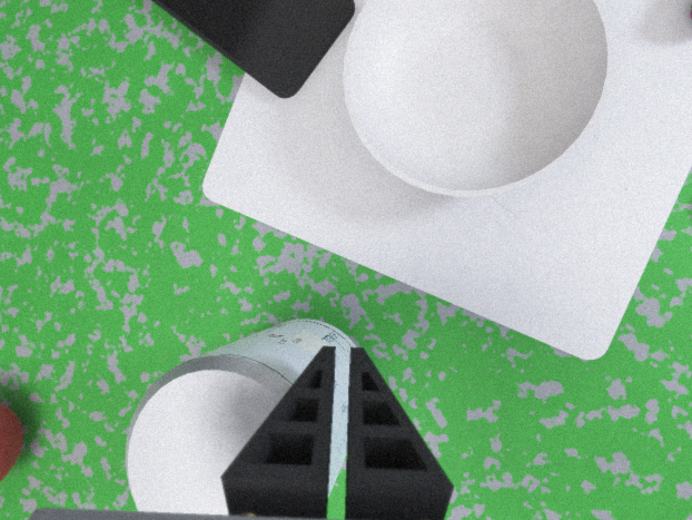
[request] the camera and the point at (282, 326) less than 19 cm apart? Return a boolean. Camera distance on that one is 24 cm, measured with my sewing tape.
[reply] False.
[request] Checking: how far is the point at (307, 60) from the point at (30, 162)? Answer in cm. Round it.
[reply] 23 cm
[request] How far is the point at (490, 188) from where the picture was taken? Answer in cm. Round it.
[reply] The camera is 23 cm from the point at (490, 188).
